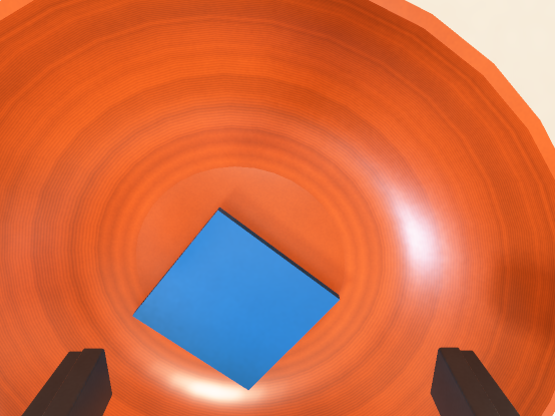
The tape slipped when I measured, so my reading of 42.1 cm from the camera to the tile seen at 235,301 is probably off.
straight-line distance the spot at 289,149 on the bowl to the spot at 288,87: 2.4 cm.
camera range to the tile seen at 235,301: 15.8 cm.
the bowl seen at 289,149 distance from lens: 14.1 cm.
